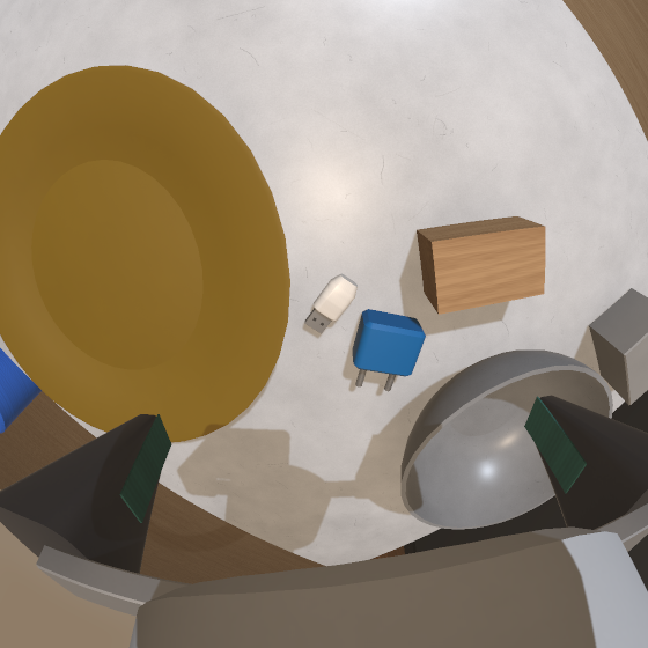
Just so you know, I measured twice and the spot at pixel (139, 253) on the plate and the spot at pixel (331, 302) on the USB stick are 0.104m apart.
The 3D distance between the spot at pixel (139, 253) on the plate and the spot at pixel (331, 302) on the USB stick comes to 0.104m.
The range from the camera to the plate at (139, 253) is 0.156m.
